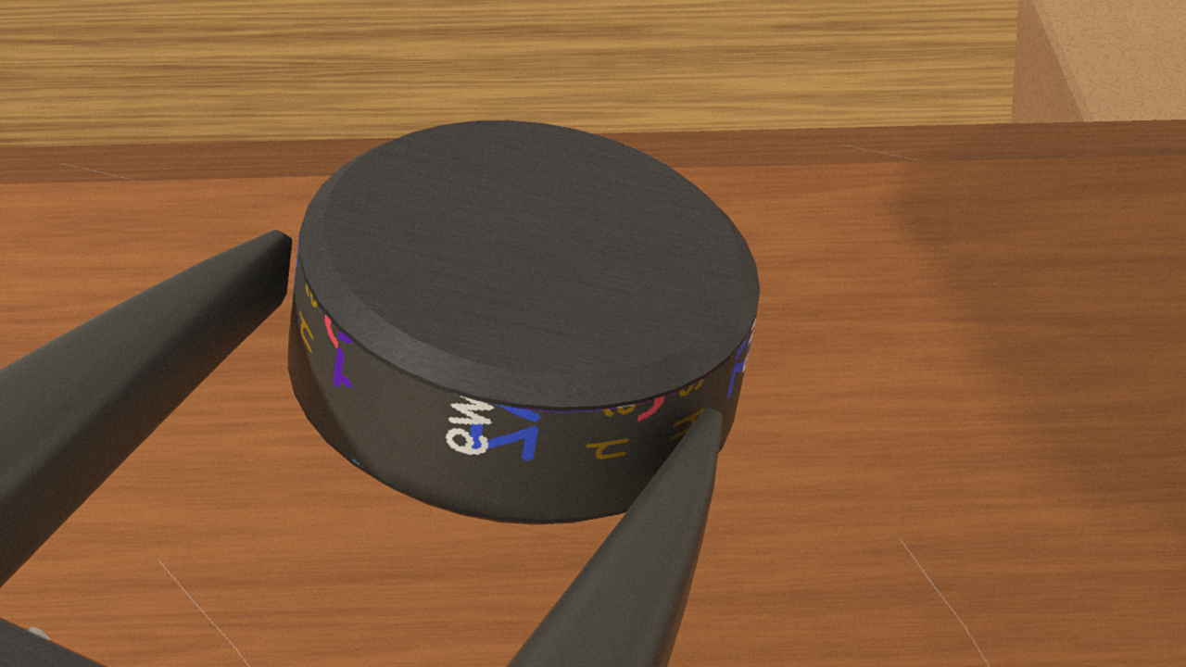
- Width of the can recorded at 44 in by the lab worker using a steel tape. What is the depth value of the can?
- around 23 in
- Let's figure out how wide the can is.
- I think there's been a mix-up: it looks like 3 in, not 44 in.
